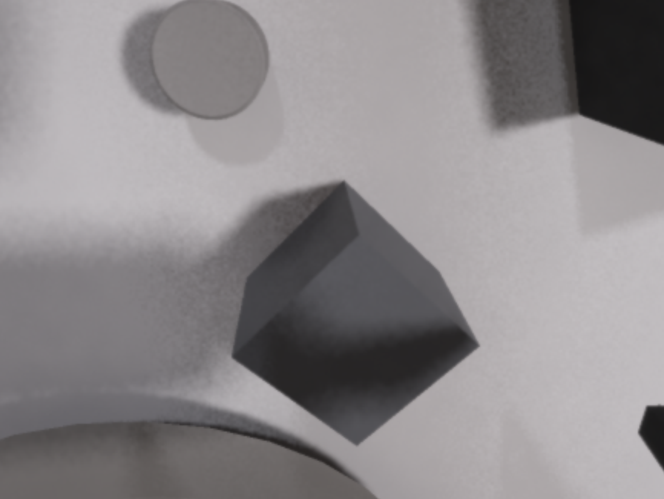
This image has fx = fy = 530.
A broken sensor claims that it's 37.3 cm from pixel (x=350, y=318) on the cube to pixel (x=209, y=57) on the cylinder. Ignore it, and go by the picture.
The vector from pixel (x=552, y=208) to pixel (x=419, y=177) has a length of 4.1 cm.
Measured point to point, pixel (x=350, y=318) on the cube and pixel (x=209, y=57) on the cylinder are 6.2 cm apart.
